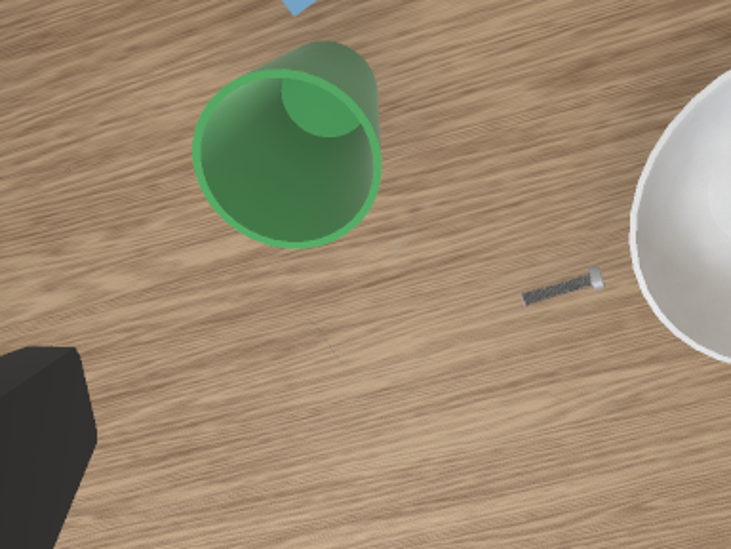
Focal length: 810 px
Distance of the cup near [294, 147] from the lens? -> roughly 14.8 inches
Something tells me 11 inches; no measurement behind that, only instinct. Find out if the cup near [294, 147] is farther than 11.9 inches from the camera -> yep
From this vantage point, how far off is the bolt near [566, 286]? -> roughly 16.3 inches
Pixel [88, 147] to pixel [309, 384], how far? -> roughly 6.7 inches
